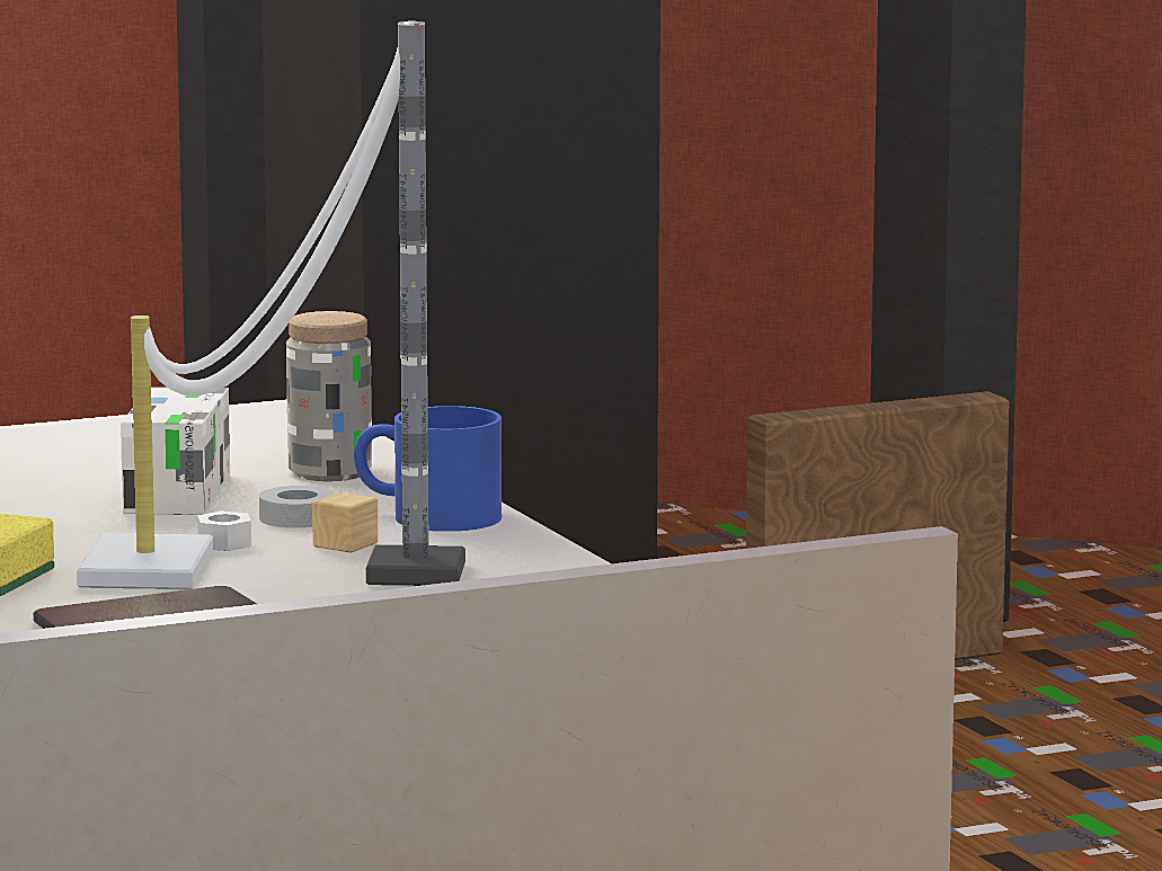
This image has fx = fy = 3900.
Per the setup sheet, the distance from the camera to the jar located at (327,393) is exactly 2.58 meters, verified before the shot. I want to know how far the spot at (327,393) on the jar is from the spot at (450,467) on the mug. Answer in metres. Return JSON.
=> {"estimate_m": 0.15}
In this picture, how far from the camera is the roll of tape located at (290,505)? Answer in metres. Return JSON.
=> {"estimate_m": 2.48}
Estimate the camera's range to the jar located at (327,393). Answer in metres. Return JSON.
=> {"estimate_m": 2.58}
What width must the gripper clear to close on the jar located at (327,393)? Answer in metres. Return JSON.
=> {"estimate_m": 0.06}
